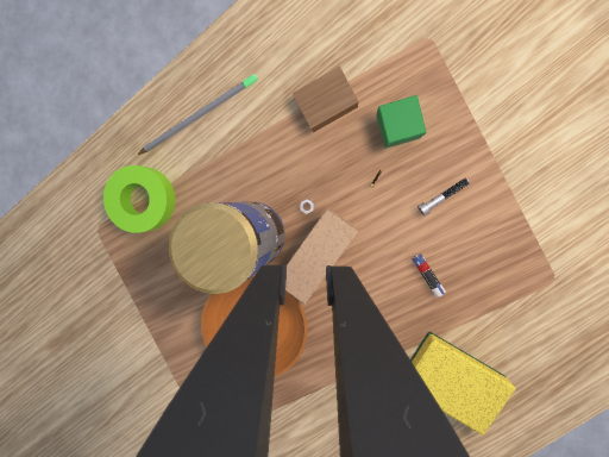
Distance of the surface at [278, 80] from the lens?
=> 37 centimetres
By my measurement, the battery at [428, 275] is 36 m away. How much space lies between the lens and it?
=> I think there's been a mix-up: it looks like 36 centimetres, not 36 m.
